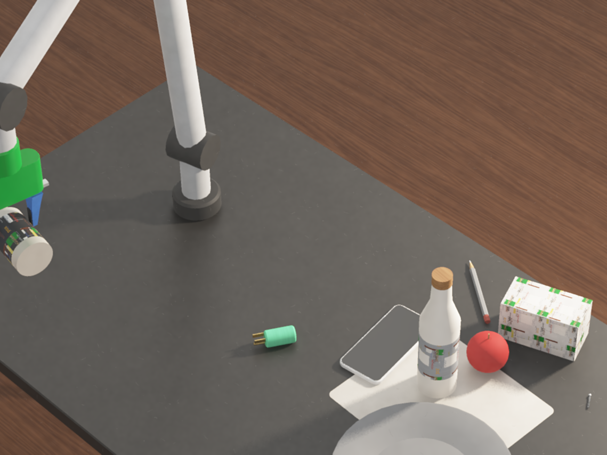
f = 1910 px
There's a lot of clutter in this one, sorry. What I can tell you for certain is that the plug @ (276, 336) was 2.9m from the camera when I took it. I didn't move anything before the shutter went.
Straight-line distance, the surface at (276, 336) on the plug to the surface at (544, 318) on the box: 0.4m.
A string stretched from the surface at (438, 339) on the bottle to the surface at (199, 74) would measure 0.9m.
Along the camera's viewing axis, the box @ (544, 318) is 2.9m out.
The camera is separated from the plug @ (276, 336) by 2.9m.
